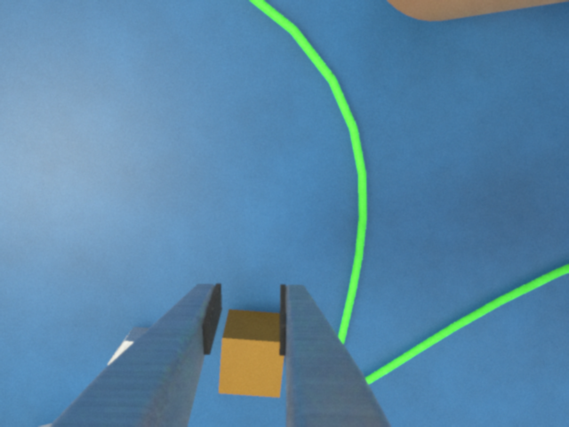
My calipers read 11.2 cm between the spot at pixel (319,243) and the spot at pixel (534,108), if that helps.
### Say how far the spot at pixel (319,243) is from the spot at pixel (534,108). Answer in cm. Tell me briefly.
Straight line: 11.2 cm.

